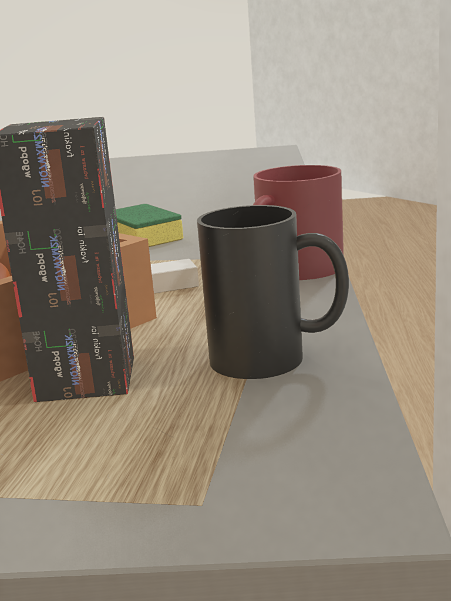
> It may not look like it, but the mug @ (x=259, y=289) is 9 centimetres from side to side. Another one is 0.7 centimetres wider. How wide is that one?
That would be 9.7 centimetres.
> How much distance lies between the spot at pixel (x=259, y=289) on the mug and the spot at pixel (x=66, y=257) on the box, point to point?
The segment joining the spot at pixel (x=259, y=289) on the mug and the spot at pixel (x=66, y=257) on the box has a length of 11.5 centimetres.
